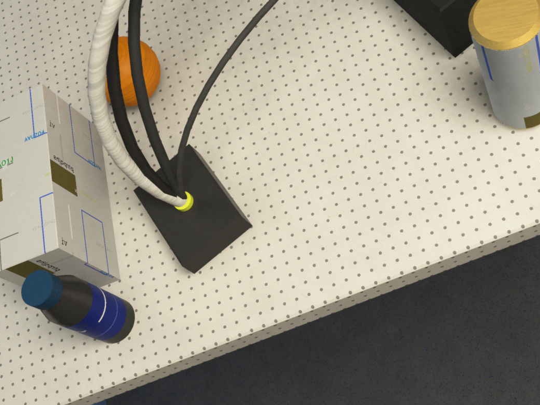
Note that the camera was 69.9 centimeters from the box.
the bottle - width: 4.1 centimeters
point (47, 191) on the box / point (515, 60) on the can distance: 40.4 centimeters
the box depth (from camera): 69.9 centimeters
